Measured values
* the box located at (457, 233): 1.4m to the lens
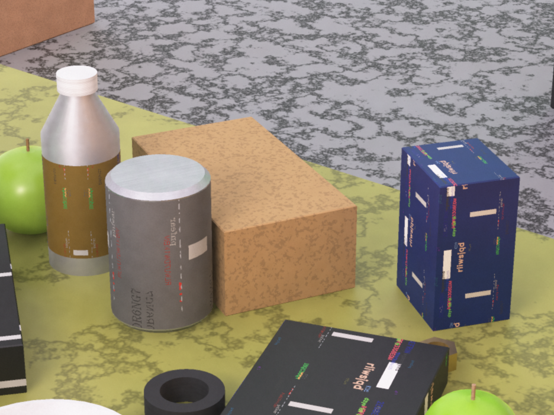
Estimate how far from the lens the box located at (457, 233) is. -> 1.4m
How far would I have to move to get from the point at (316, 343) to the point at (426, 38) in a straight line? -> 3.739m
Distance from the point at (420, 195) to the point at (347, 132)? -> 2.89m
